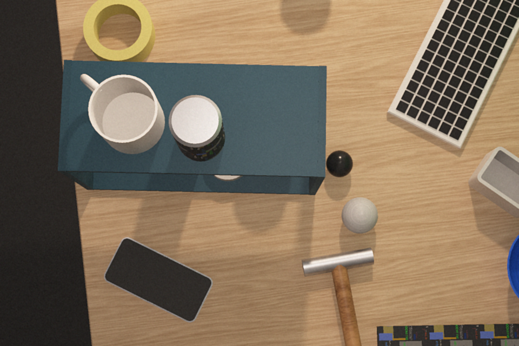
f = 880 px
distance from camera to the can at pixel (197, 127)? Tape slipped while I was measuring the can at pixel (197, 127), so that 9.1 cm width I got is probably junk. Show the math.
Actual span ~ 6.3 cm
Endpoints: (172, 134), (222, 122)
Apparent span = sqrt((222 - 172)**2 + (134 - 122)**2) = 51 px
Distance from the camera = focal length * actual span / apparent span = 880 * 6.3 / 51 = 108.7 cm
